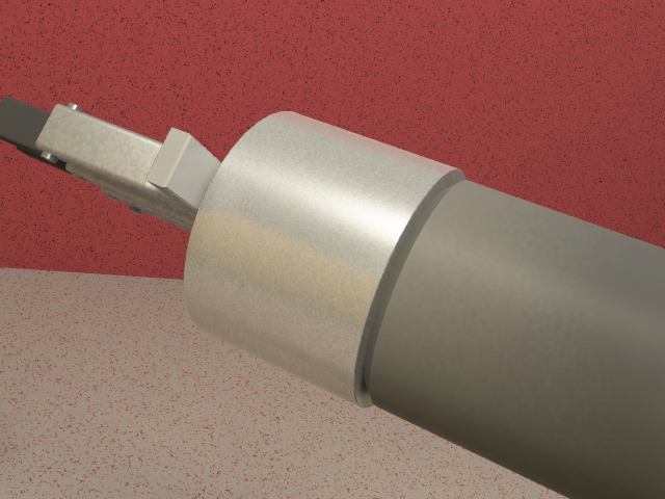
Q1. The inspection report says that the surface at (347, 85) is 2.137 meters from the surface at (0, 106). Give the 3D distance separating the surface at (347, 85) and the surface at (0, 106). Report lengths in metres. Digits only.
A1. 2.137

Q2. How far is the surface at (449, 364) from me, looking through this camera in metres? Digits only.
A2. 0.15

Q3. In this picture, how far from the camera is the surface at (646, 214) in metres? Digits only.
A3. 2.856

